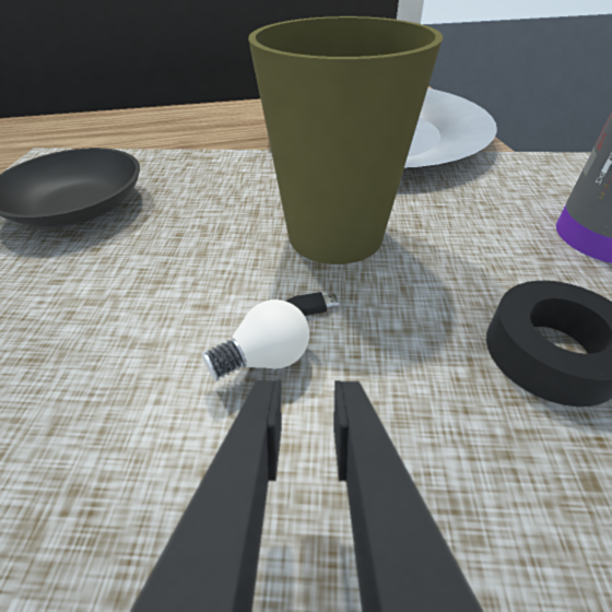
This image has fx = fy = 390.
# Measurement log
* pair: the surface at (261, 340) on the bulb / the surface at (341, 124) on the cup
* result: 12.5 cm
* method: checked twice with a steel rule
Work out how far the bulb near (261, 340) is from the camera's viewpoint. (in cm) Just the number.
20.7
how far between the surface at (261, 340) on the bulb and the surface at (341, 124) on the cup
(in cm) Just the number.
12.5
